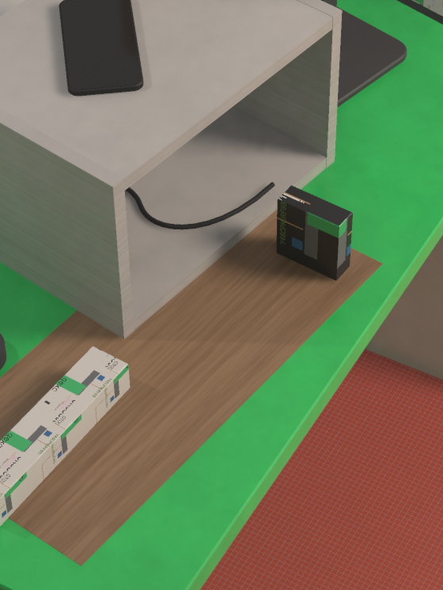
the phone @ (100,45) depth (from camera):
1.74 meters.
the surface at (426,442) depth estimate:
2.58 meters.
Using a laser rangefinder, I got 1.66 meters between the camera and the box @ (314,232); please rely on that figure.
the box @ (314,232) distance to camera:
1.66 meters.
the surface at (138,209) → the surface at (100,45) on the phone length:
0.19 meters.
